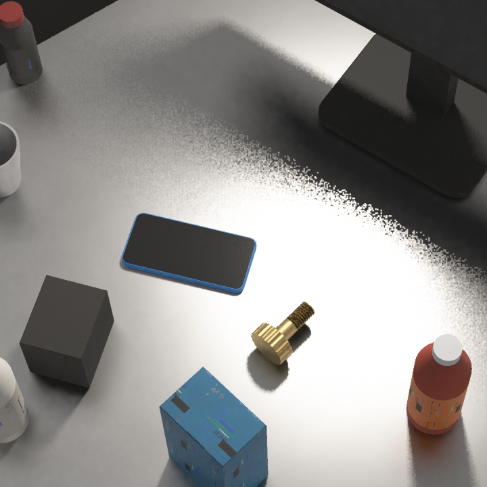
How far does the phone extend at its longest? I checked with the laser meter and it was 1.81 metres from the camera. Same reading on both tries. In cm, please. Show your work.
Distance = 181.0 cm (given)
Edge pixels: (128, 237), (250, 267)
Span in the image = √((250 - 128)² + (267 - 237)²) = 126 px
Focal length ≈ 1520 px
Actual span = distance · span in the image / focal length = 181.0 · 126 / 1520 = 15.0 cm
